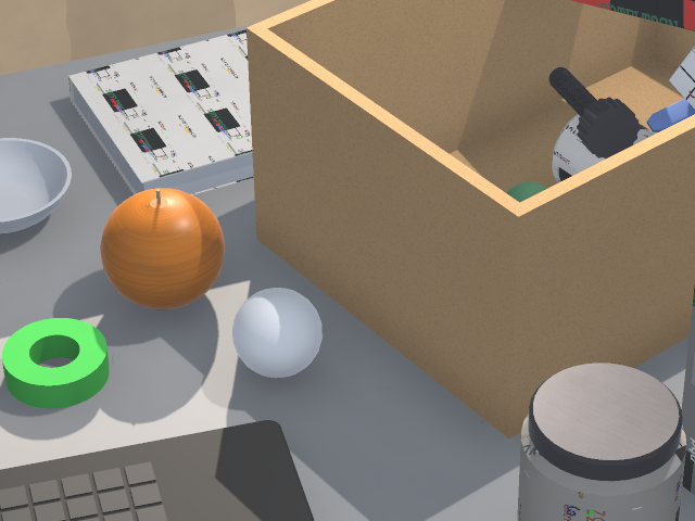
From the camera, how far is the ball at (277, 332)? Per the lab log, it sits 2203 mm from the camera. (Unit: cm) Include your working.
Depth = 220.3 cm (from the question)
No estimate is needed, so the answer is 220.3 cm.
